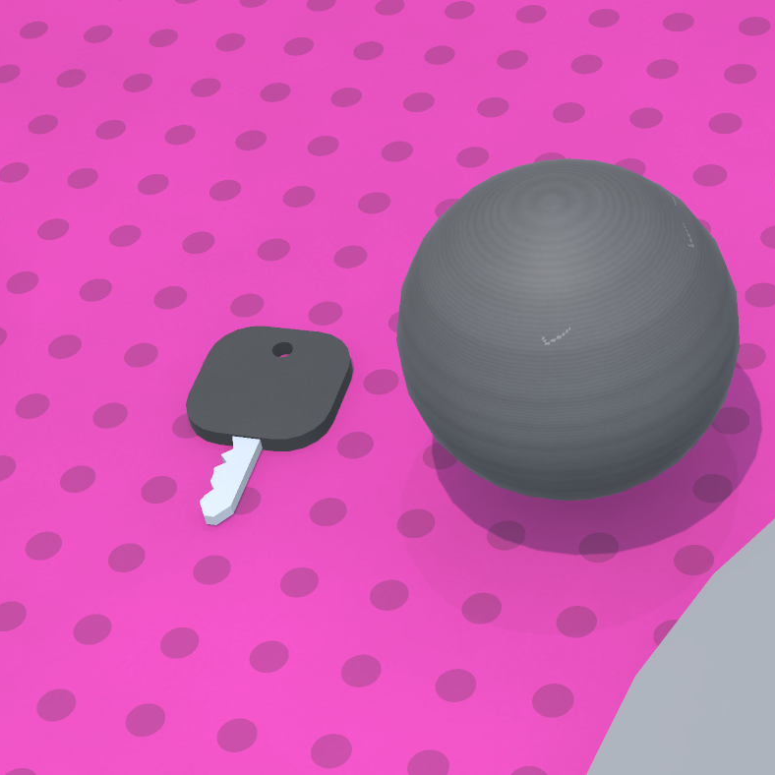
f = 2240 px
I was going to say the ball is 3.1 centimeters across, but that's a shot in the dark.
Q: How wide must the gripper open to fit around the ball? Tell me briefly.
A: Somewhere near 5.5 centimeters.
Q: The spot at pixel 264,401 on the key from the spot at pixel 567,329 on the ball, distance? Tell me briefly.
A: roughly 8.1 centimeters
